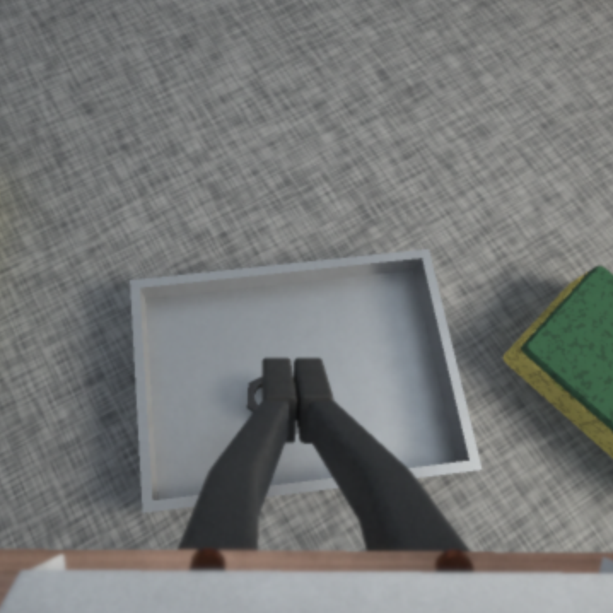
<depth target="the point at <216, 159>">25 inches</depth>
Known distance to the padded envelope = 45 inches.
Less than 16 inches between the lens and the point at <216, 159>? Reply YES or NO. NO
